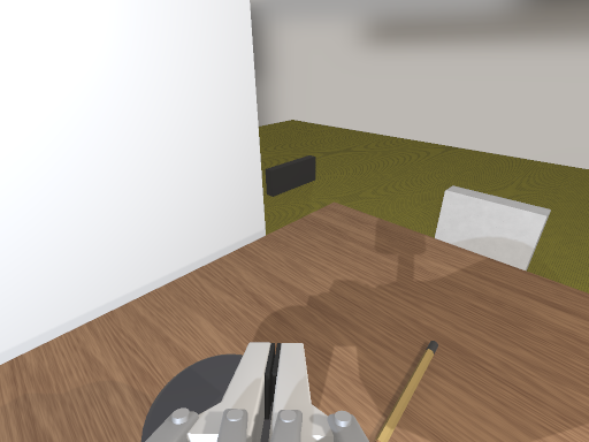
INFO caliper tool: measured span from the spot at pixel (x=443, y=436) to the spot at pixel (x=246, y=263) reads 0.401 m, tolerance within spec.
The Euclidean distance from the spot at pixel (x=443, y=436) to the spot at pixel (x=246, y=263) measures 0.401 m.
